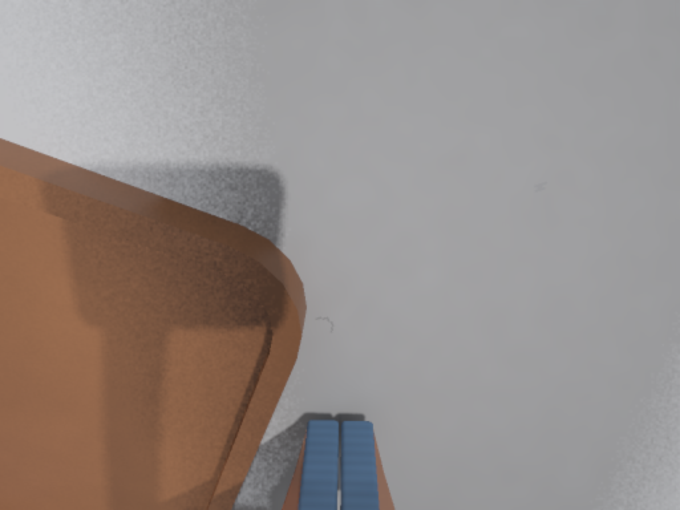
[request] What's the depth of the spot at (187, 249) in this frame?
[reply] 7.4 cm.
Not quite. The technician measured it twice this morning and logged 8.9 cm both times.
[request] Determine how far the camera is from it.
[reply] 8.9 cm.
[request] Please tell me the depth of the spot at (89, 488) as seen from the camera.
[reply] 14.3 cm.
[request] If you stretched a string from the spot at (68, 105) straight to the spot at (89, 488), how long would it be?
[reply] 14 cm.
